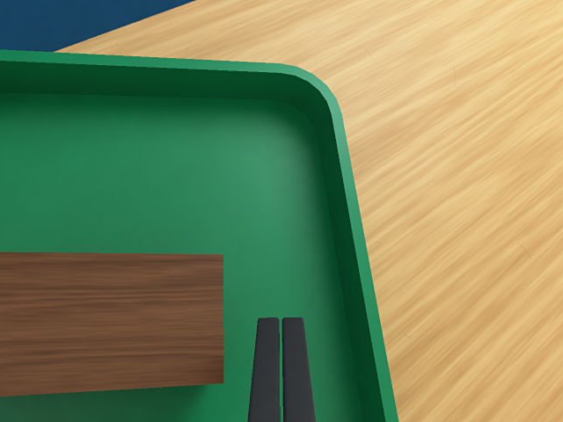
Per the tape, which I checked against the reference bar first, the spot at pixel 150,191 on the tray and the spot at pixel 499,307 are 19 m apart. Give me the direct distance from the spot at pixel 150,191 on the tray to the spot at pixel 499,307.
That 19 m doesn't fit this picture. I'd estimate 19.2 cm.
